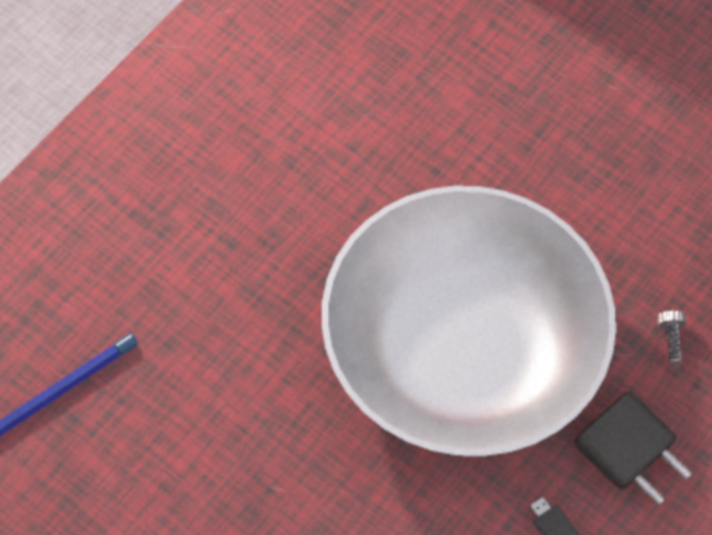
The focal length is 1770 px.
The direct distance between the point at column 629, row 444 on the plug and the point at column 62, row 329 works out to 28.3 cm.
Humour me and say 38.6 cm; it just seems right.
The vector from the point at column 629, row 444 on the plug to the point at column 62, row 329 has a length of 28.3 cm.
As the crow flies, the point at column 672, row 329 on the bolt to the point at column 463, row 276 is 10.8 cm.
